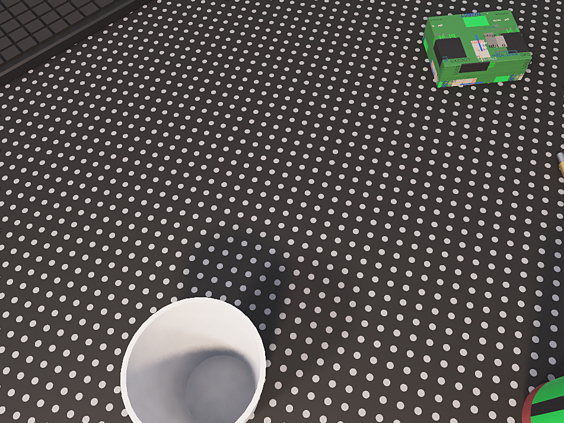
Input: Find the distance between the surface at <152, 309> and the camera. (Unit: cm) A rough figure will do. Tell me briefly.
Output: Looks like 38 centimeters.
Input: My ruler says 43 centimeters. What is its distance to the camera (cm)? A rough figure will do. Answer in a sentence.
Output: That's given as 43 centimeters.
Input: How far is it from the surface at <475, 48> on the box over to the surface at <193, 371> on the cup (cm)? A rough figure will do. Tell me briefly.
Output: 44 centimeters
